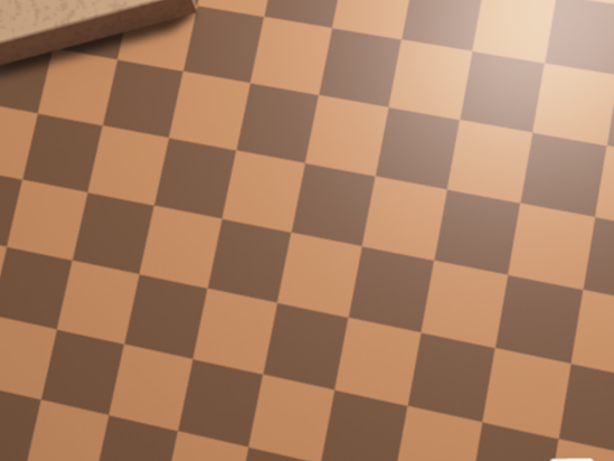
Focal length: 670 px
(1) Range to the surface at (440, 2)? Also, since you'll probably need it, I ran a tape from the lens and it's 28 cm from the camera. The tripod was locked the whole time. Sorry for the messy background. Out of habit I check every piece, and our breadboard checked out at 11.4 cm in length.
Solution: 28 cm.
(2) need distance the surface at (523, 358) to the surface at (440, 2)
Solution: 14.7 cm.
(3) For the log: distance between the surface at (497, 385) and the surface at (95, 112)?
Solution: 19.7 cm.
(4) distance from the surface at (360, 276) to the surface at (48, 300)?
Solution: 12.9 cm.
